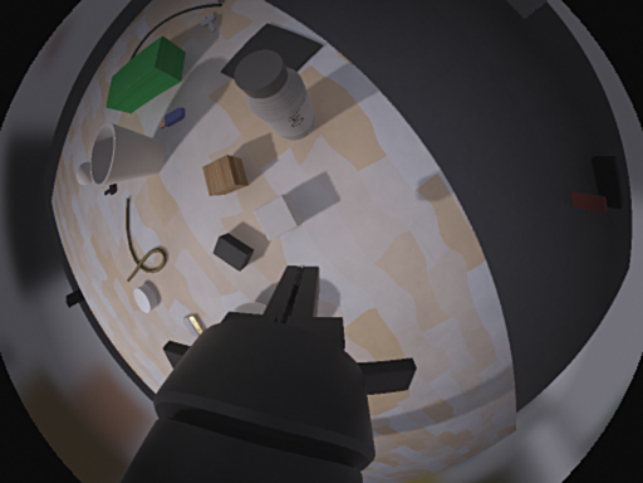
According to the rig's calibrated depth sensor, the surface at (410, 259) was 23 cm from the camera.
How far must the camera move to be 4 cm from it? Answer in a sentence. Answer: It works out to 19 cm.
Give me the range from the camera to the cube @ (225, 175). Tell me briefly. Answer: 19 cm from the camera.
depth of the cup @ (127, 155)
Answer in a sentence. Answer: It's 16 cm away.
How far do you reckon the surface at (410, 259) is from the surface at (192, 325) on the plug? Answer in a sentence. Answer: It comes to 33 cm.
